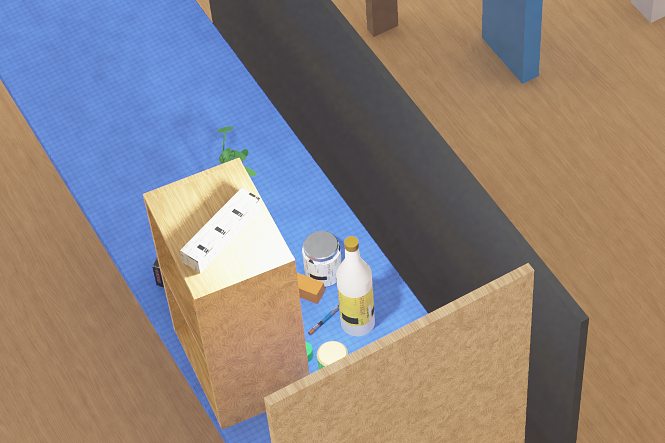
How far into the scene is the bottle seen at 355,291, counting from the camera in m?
3.79 meters
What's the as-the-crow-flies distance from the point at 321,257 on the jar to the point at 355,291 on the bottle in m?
0.17 meters
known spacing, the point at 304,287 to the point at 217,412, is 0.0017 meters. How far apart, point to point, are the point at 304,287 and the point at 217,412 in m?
0.0017 meters can't be right. It looks like about 0.38 meters.
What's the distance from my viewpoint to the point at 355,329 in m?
3.9 meters
